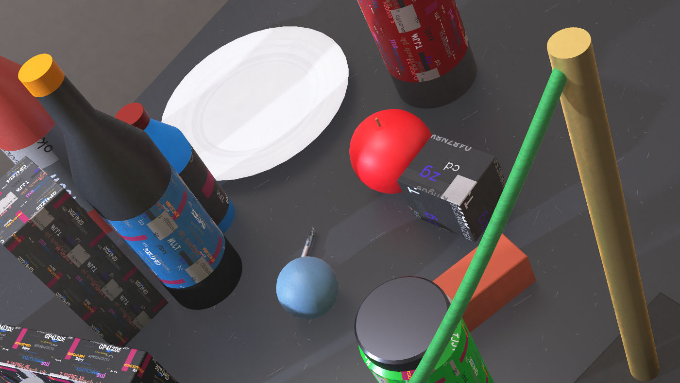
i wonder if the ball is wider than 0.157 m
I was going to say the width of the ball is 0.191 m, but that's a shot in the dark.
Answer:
no
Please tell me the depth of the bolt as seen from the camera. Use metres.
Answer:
0.924 m
